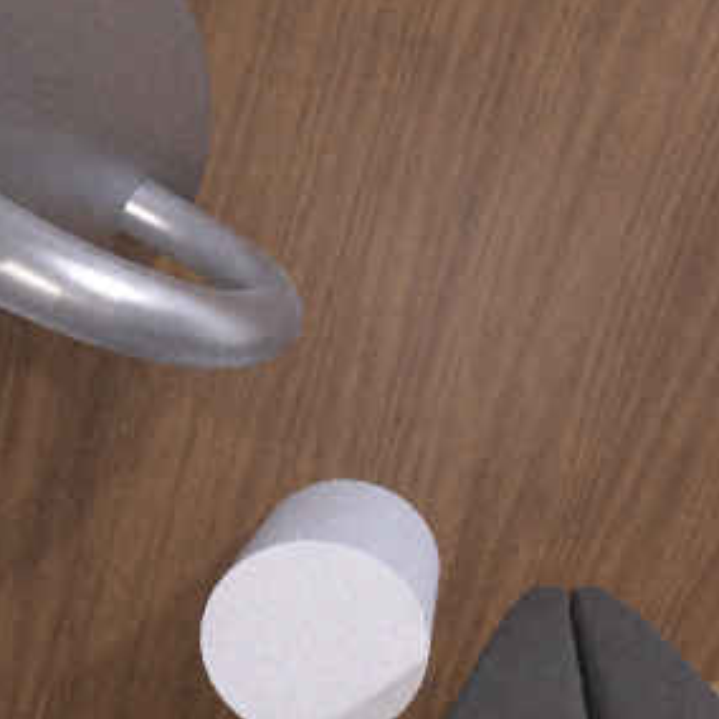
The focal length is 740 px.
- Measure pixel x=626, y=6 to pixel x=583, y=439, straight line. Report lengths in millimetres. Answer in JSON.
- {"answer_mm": 86}
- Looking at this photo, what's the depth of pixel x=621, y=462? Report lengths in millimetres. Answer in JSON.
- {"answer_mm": 151}
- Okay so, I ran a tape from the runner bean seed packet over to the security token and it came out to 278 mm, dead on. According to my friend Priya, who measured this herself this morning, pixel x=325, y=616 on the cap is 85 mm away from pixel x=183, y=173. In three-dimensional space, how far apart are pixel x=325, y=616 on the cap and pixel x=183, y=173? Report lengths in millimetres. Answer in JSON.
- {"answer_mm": 85}
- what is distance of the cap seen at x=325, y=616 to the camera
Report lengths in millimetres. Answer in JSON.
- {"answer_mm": 134}
